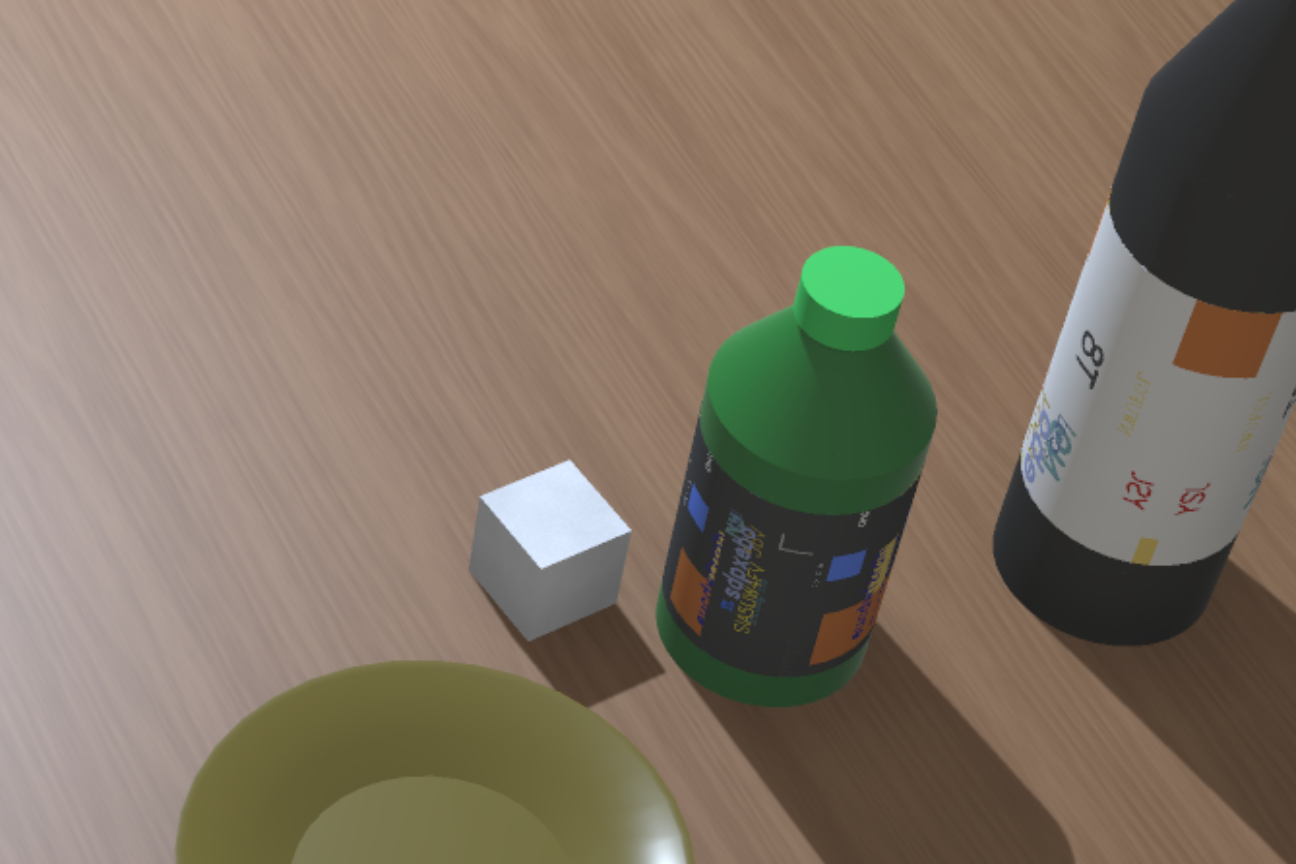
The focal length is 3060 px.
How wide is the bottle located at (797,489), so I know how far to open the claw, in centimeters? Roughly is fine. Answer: Something like 7 centimeters.
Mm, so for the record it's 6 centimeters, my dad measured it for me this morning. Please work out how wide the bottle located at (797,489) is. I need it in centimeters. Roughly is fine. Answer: 6 centimeters, as you mentioned.
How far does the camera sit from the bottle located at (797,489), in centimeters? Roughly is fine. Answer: Depth: 80 centimeters.
